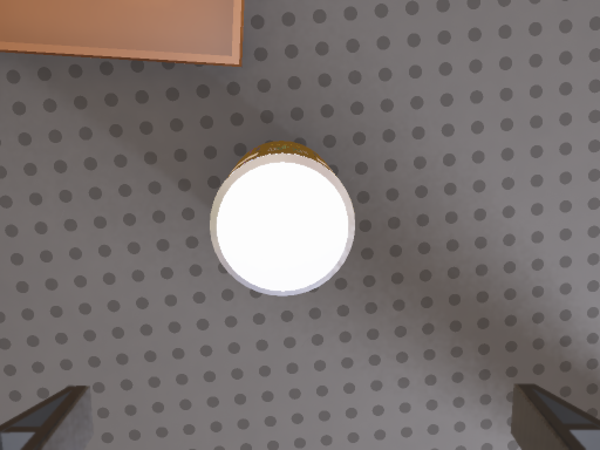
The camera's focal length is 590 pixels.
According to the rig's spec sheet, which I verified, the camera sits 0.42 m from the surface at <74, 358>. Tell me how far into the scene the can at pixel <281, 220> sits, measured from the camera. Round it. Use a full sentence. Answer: Relative to the camera, the can at pixel <281, 220> sits at a depth of 0.29 m.
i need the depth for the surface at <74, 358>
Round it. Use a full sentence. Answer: The scene depth at the surface at <74, 358> is 0.42 m.
